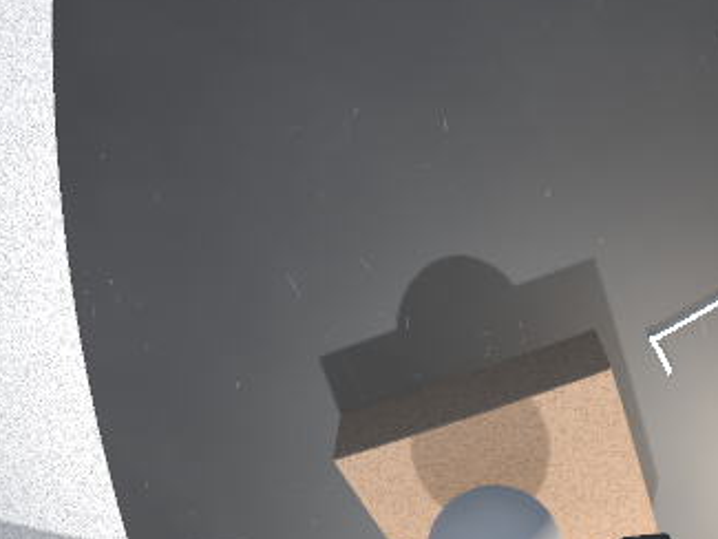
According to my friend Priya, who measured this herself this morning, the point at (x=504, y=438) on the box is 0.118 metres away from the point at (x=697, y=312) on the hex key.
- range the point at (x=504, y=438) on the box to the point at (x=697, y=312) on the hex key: 0.118 metres
